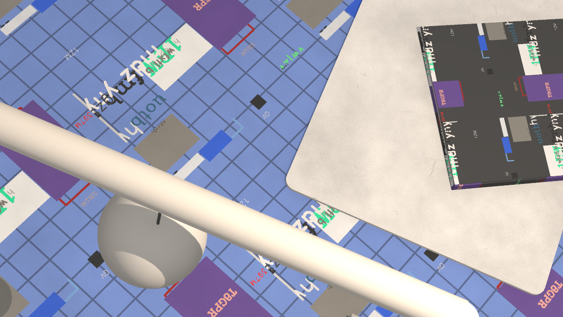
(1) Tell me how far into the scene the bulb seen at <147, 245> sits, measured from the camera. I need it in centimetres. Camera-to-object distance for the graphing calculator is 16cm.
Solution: Around 57.4cm.
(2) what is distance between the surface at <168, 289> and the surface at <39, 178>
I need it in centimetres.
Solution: About 12.6cm apart.
